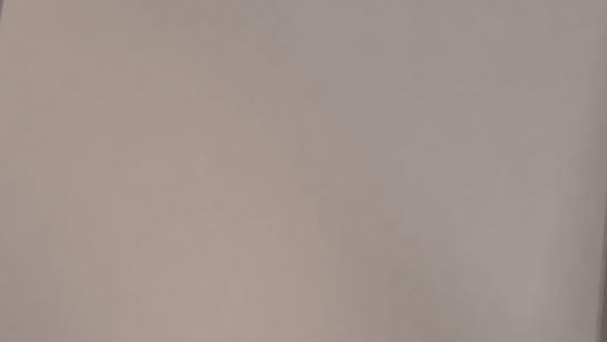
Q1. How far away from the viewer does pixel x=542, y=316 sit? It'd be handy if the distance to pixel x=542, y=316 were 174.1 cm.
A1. About 29.8 cm.

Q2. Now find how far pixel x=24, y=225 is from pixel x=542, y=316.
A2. About 6 cm.

